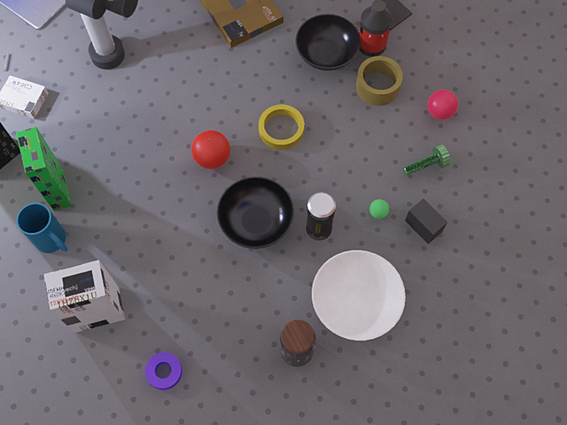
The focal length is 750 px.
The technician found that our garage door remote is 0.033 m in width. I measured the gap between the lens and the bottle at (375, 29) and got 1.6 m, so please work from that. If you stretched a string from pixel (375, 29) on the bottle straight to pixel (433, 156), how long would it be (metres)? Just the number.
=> 0.3
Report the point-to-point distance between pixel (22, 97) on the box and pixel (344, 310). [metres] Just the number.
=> 0.8
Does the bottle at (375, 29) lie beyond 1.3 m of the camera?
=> yes
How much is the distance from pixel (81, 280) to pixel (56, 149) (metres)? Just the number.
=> 0.4
